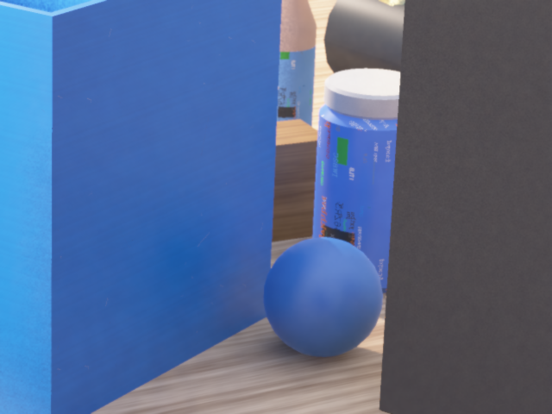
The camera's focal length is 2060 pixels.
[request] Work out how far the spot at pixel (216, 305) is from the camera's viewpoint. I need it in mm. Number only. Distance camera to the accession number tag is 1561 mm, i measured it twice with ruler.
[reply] 1159
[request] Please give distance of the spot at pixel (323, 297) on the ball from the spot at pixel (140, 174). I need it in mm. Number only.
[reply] 127
